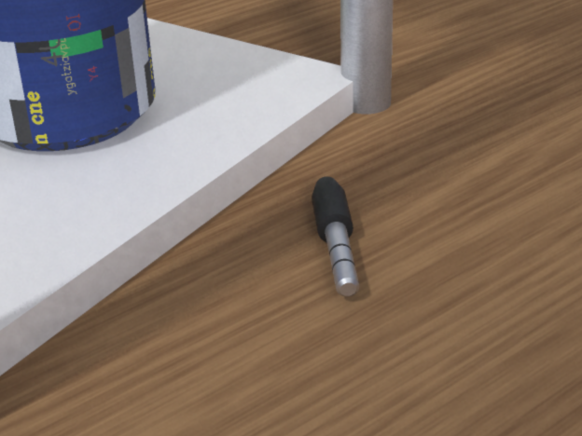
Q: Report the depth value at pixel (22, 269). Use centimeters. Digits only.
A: 28.2
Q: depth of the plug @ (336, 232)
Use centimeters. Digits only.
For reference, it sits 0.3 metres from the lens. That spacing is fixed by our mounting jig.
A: 30
